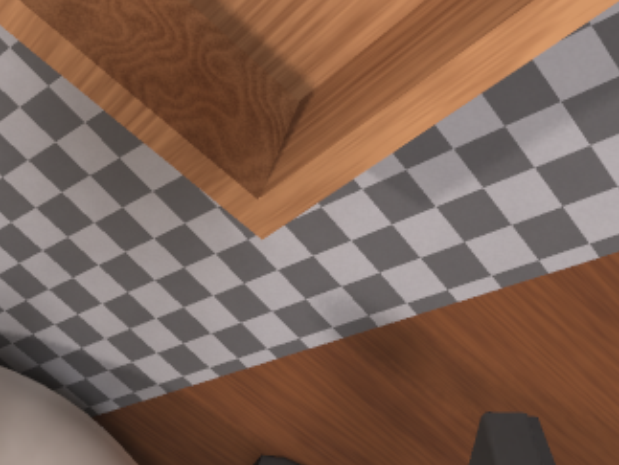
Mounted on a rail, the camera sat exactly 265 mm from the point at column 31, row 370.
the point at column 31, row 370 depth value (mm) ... 265
